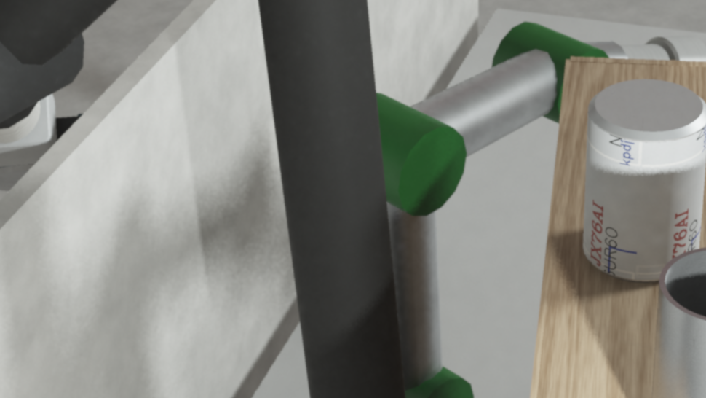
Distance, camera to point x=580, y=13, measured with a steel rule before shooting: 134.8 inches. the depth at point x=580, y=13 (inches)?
134.8 inches

